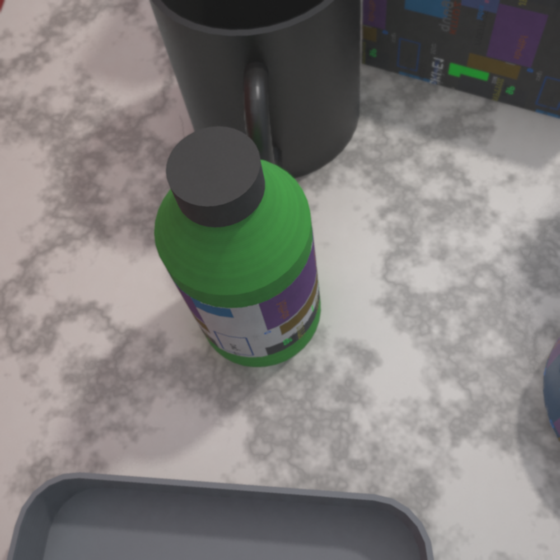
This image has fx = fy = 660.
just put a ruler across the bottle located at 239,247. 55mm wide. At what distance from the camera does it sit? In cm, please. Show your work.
Real size ≈ 5.5 cm (your figure)
Edge pixels: (174, 284), (308, 206)
Apparent size = √((308 − 174)² + (284 − 206)²) = 155 px
Distance = focal length × real size ÷ apparent size = 660 × 5.5 ÷ 155 = 23.4 cm
